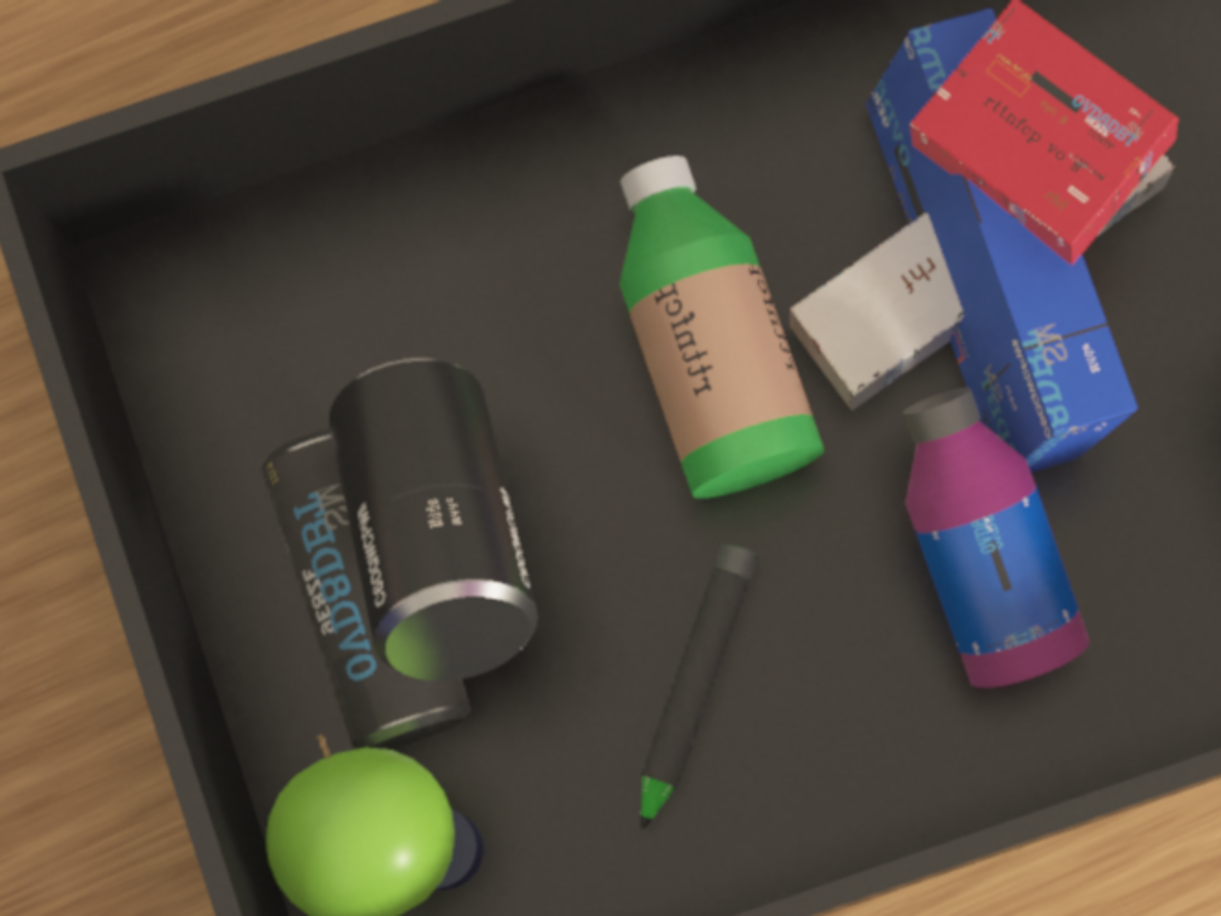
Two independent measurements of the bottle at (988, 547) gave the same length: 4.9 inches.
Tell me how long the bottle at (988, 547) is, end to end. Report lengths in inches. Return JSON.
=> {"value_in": 4.9}
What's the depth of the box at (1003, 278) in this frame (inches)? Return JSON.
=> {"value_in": 46.5}
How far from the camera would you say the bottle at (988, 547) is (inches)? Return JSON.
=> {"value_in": 46.8}
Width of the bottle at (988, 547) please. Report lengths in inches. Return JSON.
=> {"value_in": 2.1}
